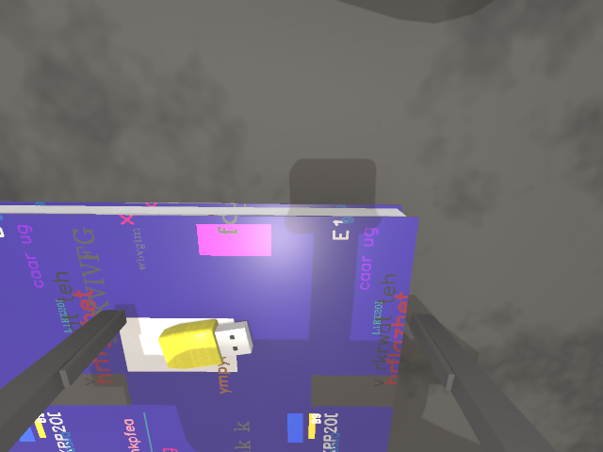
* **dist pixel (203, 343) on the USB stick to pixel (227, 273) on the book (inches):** 1
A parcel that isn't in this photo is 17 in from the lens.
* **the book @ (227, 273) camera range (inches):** 4
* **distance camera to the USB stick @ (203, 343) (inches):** 4
